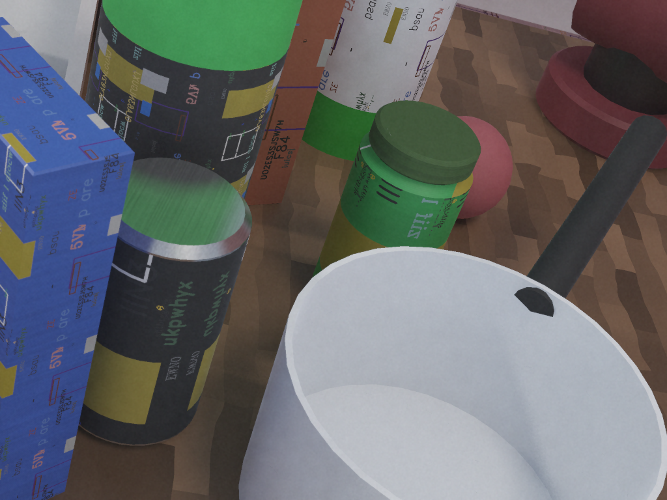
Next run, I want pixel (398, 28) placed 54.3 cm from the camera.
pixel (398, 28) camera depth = 67.6 cm
